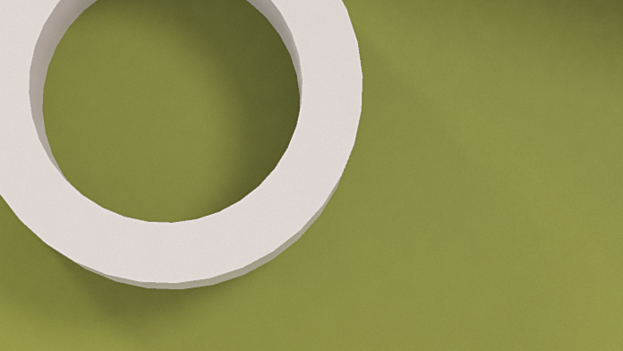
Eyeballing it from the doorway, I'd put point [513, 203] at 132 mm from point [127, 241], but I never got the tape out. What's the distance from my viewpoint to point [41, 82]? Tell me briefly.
804 mm from the camera.

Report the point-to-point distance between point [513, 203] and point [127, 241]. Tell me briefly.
122 mm

